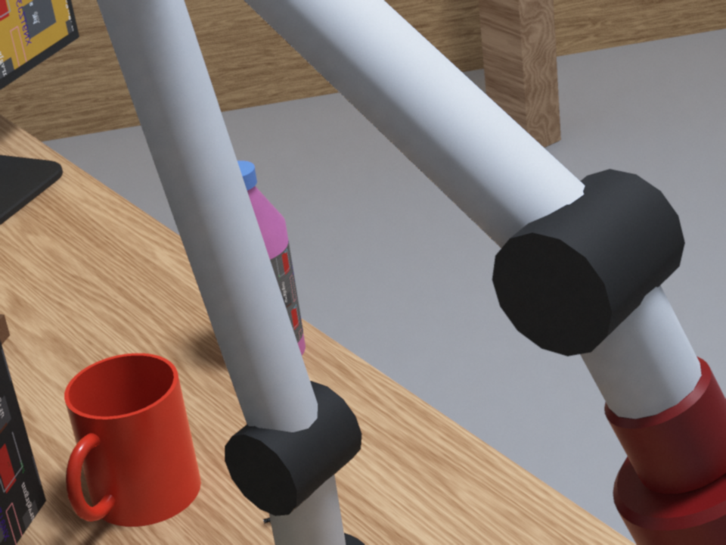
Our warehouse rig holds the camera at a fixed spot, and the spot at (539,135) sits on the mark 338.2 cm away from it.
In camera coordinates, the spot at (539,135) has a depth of 338.2 cm.
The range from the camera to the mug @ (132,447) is 103.2 cm.
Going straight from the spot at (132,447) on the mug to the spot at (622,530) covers 136.7 cm.
